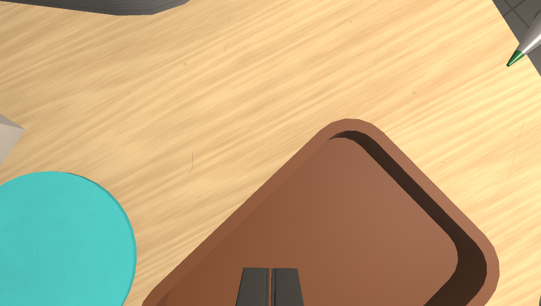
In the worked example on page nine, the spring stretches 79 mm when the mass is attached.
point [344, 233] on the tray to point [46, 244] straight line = 153 mm
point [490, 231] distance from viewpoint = 175 mm
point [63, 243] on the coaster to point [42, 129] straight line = 63 mm
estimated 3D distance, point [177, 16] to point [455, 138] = 168 mm
